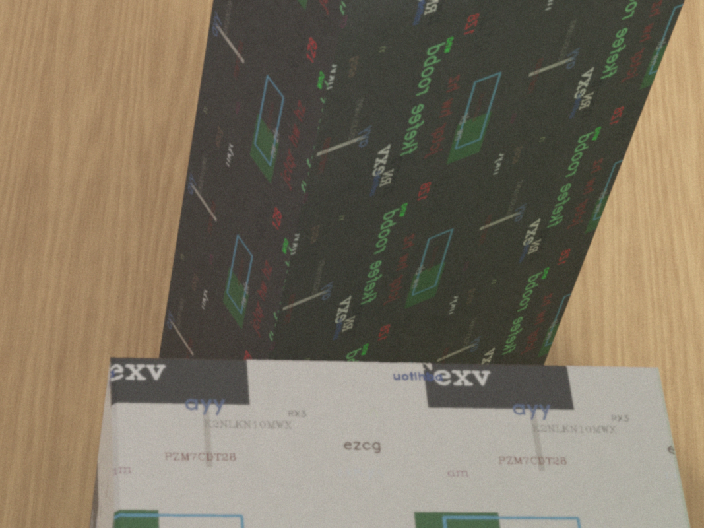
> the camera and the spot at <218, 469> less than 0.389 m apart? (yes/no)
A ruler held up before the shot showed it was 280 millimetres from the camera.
Yes.
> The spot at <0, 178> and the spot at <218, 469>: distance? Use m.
0.205 m.
